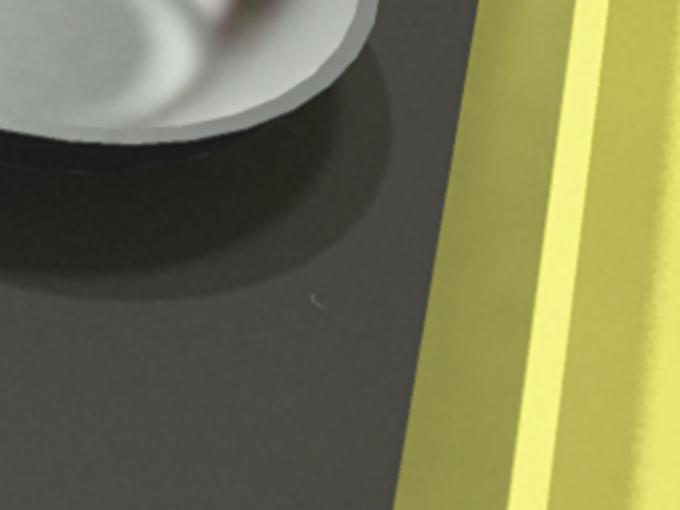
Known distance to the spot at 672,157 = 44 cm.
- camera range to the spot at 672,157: 44 cm
